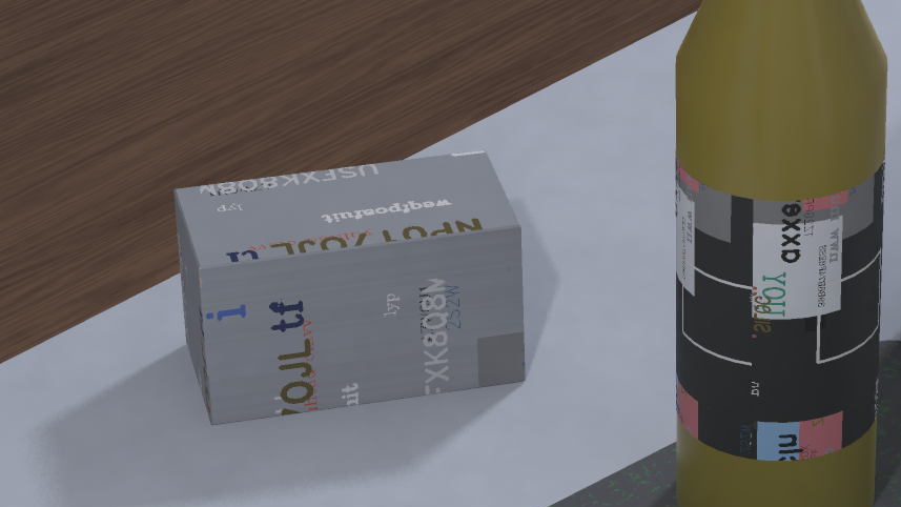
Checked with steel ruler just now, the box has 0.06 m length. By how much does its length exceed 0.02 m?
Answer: 0.04 m
